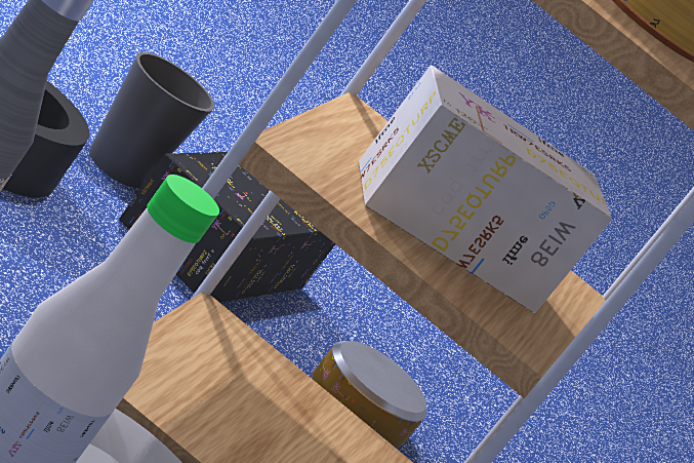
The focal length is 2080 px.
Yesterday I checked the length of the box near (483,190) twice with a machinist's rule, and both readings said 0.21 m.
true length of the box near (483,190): 0.21 m.
